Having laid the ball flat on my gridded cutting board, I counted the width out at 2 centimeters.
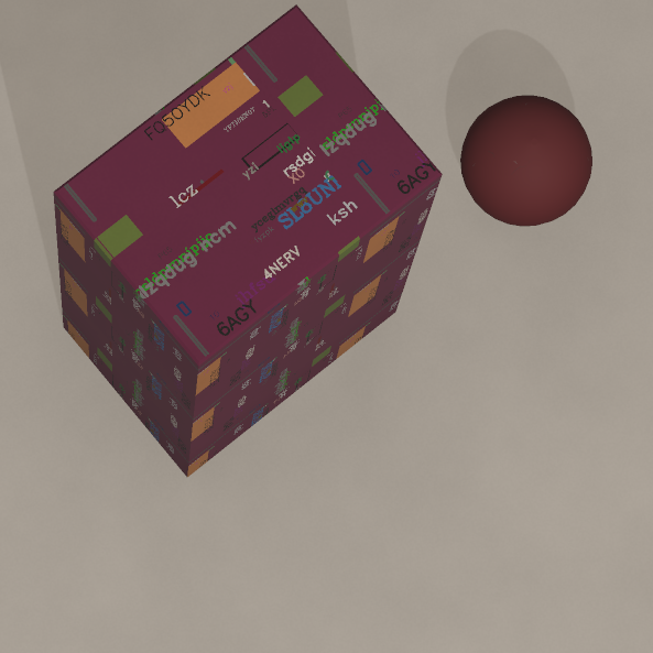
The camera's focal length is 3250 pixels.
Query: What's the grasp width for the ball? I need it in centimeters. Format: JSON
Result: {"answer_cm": 2}
